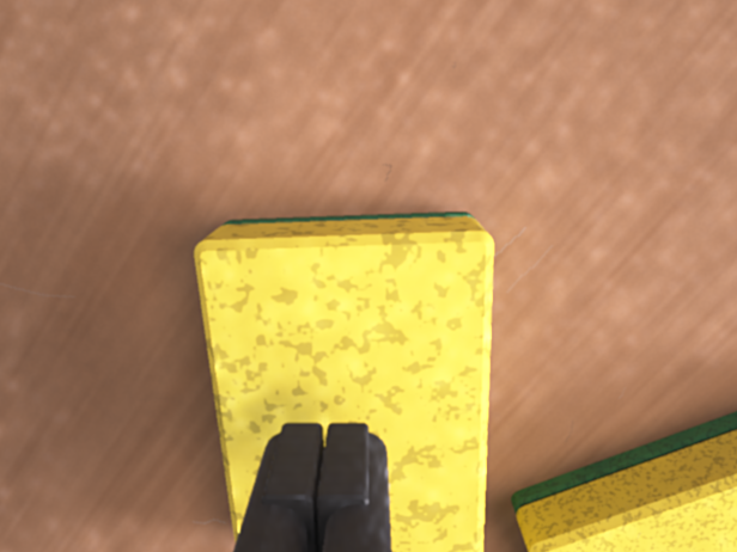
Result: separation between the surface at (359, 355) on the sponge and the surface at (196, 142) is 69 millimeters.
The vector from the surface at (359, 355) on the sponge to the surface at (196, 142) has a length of 69 millimeters.
